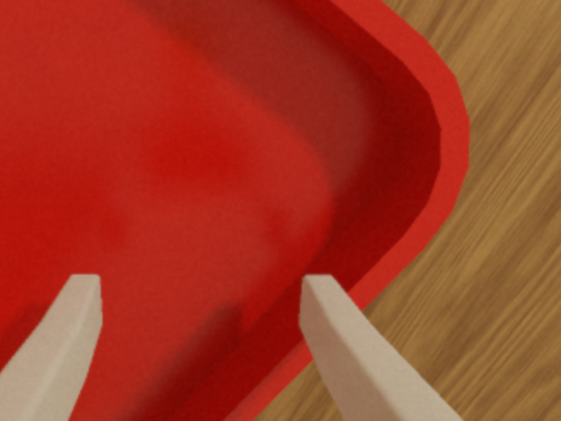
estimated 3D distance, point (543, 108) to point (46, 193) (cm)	17
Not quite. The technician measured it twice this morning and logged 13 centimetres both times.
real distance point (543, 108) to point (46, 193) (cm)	13
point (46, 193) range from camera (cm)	10
